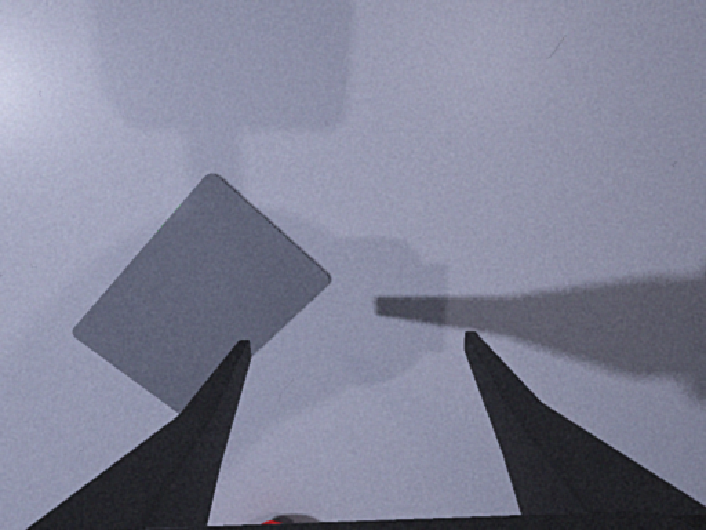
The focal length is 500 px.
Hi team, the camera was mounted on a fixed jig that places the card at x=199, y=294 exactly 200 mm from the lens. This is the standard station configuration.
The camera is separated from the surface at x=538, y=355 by 205 mm.
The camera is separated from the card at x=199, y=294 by 200 mm.
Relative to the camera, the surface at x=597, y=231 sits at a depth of 184 mm.
